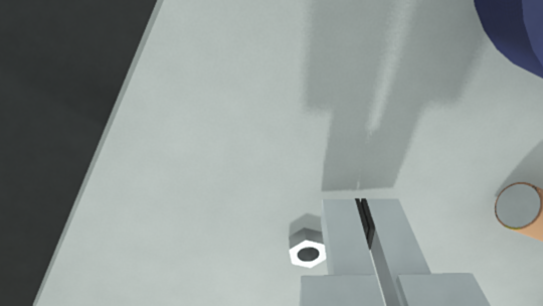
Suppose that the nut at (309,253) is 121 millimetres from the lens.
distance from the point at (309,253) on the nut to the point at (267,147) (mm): 47
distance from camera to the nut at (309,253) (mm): 121
